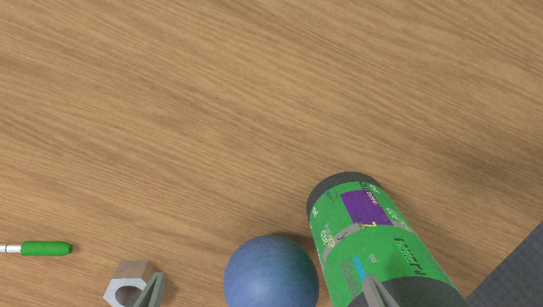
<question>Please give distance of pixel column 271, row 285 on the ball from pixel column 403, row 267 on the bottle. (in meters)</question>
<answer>approx. 0.082m</answer>
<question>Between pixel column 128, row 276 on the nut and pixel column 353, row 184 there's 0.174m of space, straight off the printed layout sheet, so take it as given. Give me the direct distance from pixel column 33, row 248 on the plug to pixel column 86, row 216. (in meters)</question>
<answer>approx. 0.046m</answer>
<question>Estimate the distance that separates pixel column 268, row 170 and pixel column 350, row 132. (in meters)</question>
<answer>approx. 0.059m</answer>
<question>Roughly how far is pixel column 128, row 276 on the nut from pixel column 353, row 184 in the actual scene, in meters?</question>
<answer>0.174m</answer>
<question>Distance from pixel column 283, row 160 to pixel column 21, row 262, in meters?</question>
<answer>approx. 0.224m</answer>
